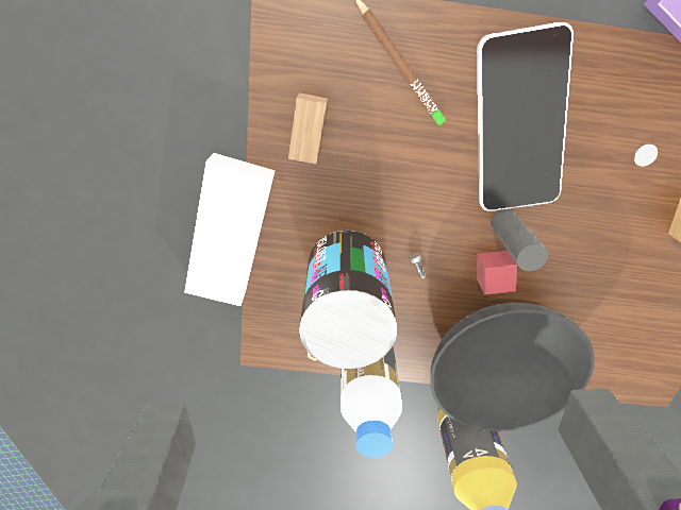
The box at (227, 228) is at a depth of 0.389 m.
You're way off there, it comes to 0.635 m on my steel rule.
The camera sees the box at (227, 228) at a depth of 0.635 m.
